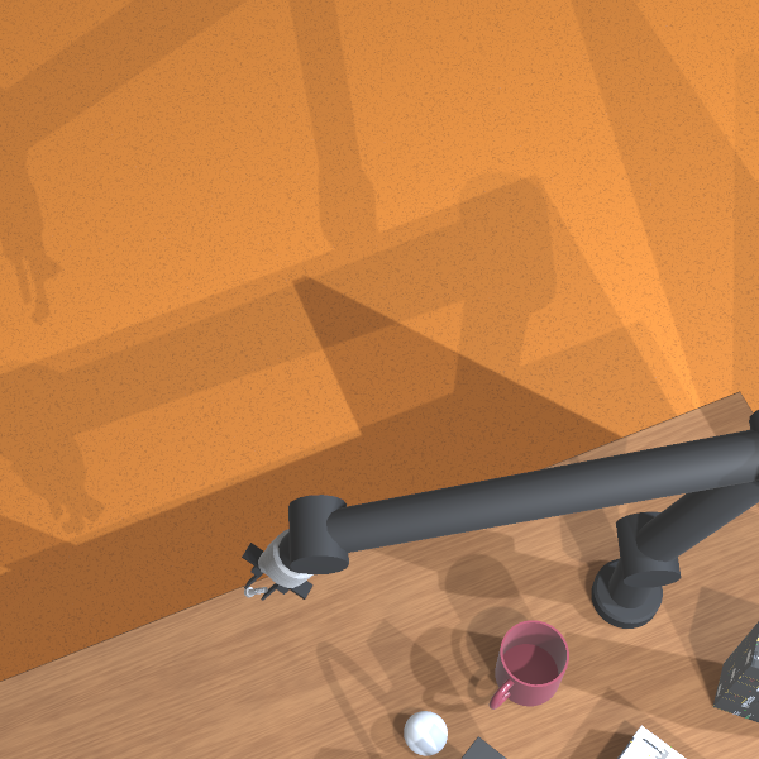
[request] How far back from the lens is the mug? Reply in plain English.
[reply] About 182 centimetres.
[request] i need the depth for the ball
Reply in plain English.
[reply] 175 centimetres or so.
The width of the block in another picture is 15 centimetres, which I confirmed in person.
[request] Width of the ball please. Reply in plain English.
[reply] I'd estimate 6 centimetres.
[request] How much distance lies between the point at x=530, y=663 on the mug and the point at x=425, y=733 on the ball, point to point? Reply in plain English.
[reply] I'd say 18 centimetres.
